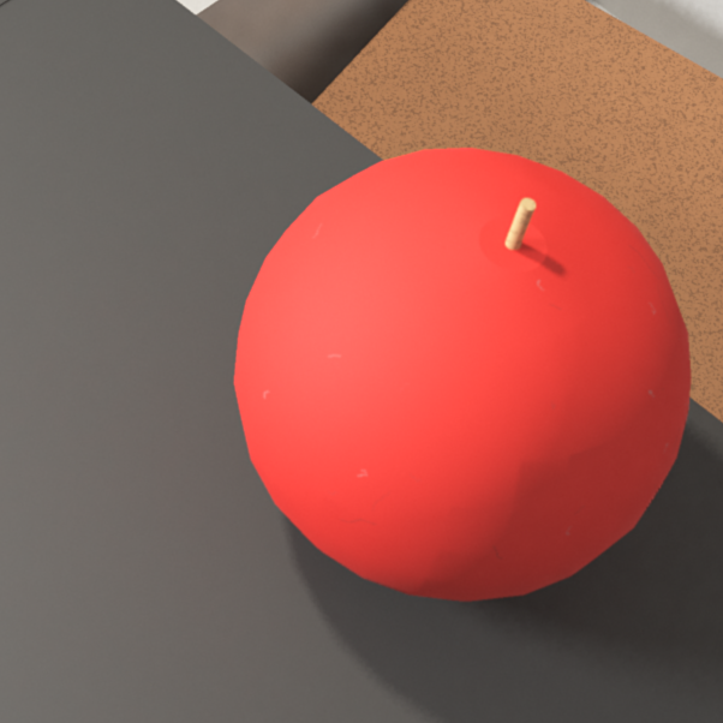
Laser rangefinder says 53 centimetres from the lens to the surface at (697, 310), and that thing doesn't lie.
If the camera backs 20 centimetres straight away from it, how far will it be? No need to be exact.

73 centimetres.

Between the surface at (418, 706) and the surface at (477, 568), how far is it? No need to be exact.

4 centimetres.

